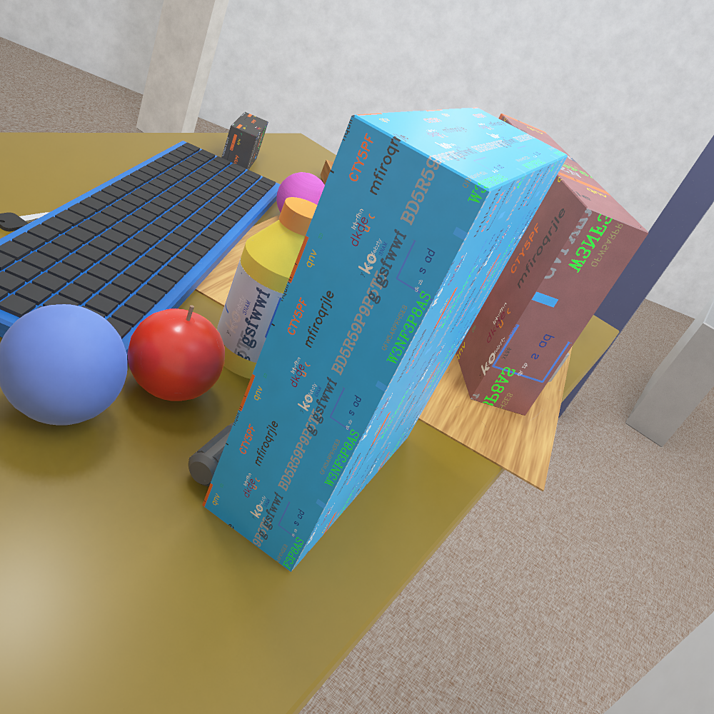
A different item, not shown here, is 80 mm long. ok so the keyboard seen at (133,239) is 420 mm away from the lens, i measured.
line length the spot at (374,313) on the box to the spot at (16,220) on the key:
291 mm.
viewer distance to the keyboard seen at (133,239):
420 mm.
